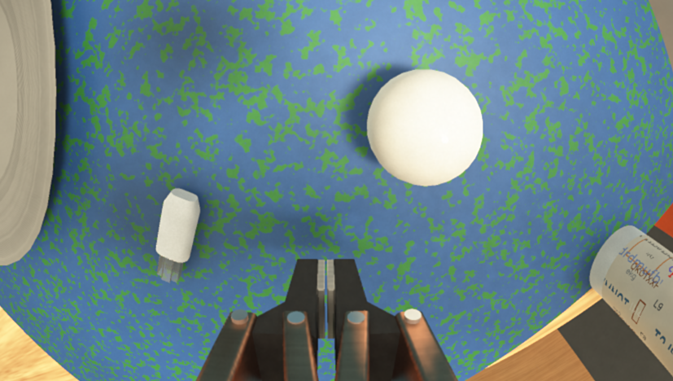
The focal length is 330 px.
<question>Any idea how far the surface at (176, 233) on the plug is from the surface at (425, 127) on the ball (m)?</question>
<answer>0.115 m</answer>
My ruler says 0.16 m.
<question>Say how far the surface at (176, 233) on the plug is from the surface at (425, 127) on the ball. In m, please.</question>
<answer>0.16 m</answer>
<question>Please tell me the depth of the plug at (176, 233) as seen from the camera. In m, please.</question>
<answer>0.195 m</answer>
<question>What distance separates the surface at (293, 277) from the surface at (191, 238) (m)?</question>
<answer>0.095 m</answer>
